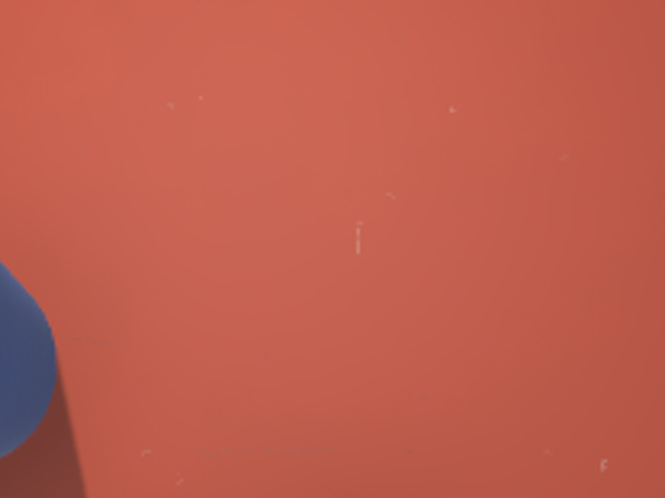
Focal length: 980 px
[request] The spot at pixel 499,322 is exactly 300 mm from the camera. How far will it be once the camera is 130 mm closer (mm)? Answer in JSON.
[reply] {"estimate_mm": 170}
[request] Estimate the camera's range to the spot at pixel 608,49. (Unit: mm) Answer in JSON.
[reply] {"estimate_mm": 316}
